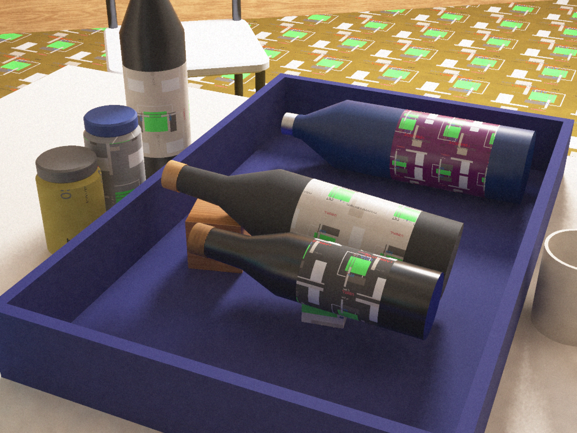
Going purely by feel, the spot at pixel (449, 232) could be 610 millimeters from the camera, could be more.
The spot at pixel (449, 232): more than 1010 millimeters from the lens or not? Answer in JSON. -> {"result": false}
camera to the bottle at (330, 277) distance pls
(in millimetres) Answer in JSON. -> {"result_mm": 689}
